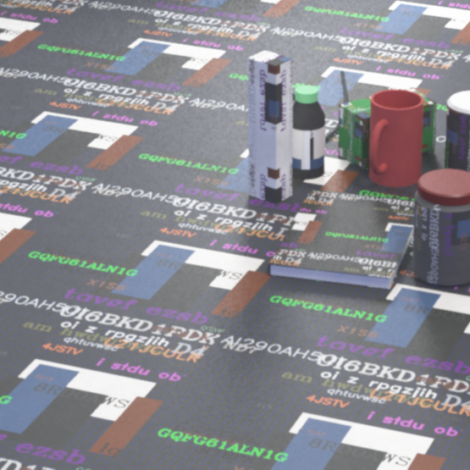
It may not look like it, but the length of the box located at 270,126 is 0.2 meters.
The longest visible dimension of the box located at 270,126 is 0.2 meters.
